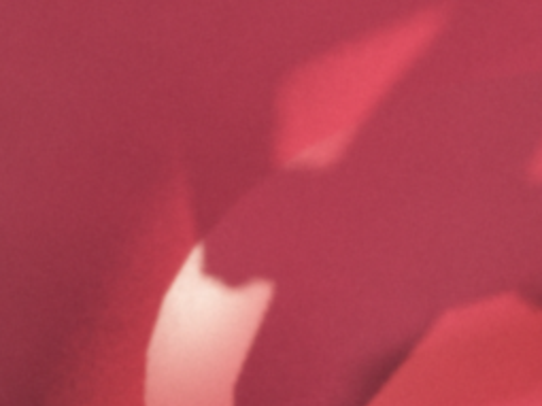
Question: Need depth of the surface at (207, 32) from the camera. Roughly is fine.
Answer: 0.07 m

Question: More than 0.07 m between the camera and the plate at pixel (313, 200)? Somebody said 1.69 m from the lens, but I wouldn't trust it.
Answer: yes

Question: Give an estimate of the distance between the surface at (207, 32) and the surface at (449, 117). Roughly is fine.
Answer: 0.03 m

